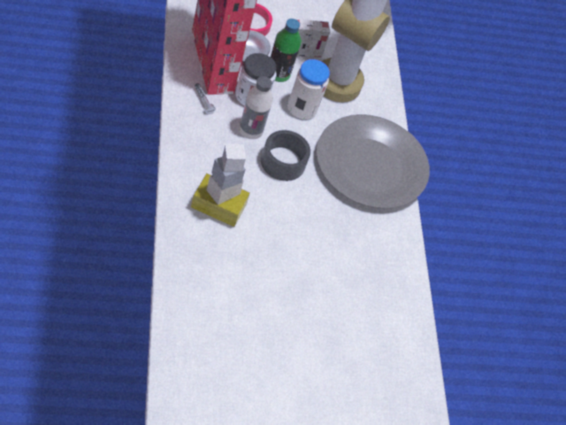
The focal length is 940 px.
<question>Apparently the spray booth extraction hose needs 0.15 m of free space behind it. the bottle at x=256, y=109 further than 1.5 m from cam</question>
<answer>yes</answer>
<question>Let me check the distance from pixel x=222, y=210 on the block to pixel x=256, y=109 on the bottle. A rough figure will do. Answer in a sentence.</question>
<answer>Taking depth into account, pixel x=222, y=210 on the block and pixel x=256, y=109 on the bottle are 0.2 m apart.</answer>
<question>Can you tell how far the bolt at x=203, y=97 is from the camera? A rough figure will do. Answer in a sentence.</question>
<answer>Measured from the camera, the bolt at x=203, y=97 is 2 m away.</answer>
